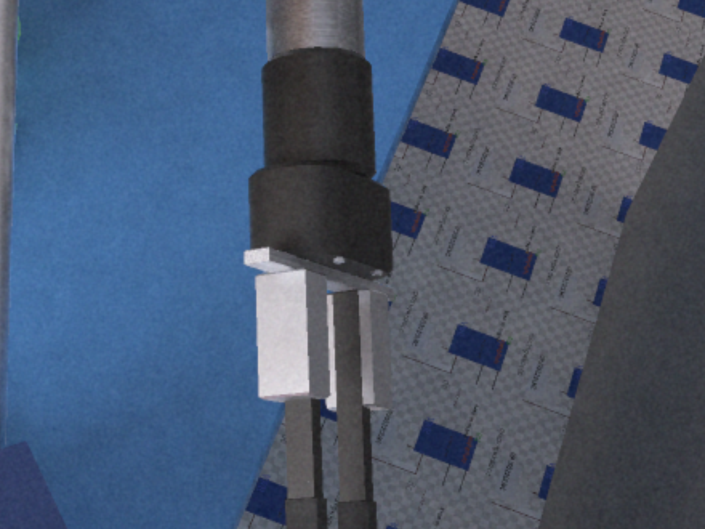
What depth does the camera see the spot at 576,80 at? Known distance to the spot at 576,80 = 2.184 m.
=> That's 2.184 m.
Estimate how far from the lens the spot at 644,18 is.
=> That's 2.289 m.
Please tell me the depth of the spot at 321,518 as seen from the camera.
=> 0.609 m from the camera.
